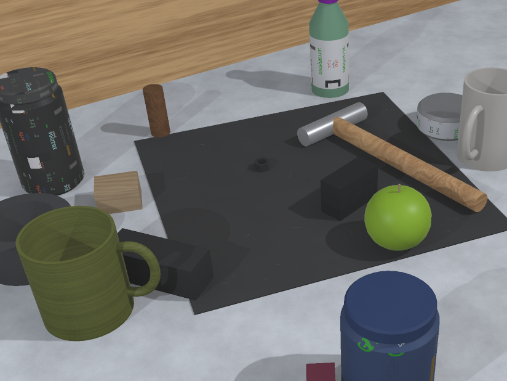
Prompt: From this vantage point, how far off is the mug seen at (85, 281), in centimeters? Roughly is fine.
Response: 69

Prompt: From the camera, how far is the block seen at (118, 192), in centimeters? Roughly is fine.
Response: 89

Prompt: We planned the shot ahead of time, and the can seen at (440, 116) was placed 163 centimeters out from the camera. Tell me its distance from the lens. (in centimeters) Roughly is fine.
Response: 163

